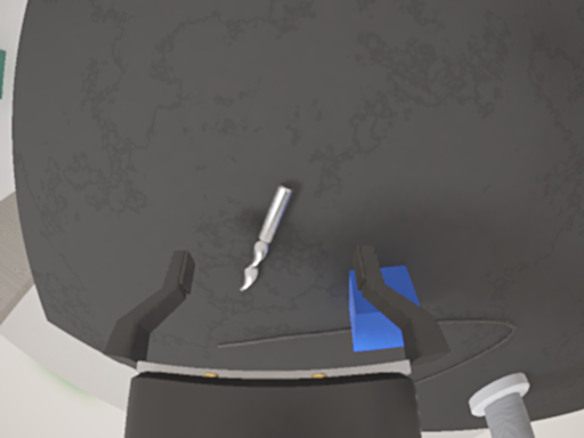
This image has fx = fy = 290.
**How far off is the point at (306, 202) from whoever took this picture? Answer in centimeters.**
Approx. 15.8 cm.

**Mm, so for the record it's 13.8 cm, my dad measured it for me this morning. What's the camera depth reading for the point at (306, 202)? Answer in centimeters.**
13.8 cm.

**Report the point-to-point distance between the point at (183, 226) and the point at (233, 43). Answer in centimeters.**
Approx. 9.6 cm.

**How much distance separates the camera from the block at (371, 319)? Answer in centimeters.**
Approx. 13.2 cm.

